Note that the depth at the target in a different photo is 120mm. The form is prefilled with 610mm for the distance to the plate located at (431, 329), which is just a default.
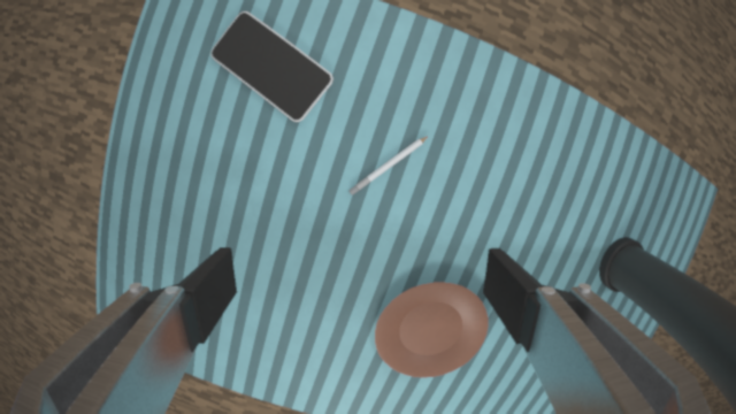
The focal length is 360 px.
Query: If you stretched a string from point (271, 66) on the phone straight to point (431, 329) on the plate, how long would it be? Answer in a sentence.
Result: In the real scene, point (271, 66) on the phone and point (431, 329) on the plate are separated by 411mm, point to point.
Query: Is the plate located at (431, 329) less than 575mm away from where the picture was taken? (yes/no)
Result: Yes.
